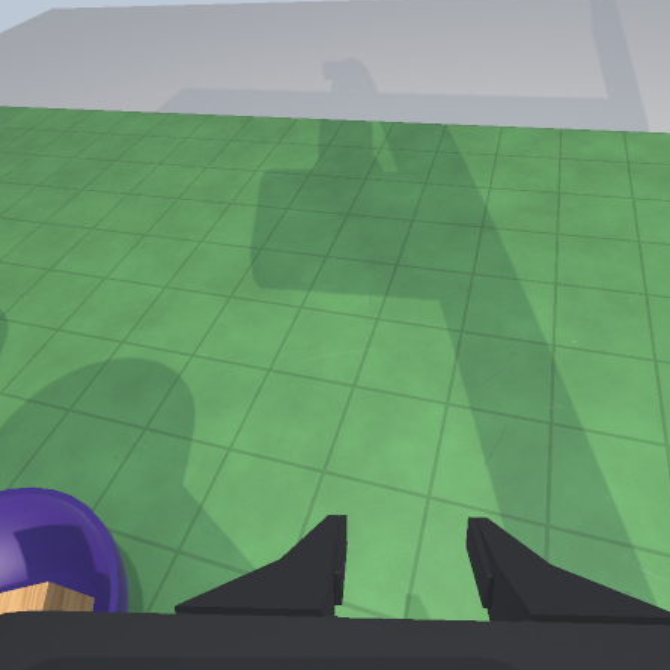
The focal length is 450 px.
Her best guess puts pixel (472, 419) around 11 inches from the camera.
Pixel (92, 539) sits 9 inches from the camera.
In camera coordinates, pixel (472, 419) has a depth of 10 inches.
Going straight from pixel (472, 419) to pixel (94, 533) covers 8 inches.
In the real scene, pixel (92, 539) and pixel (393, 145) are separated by 17 inches, point to point.
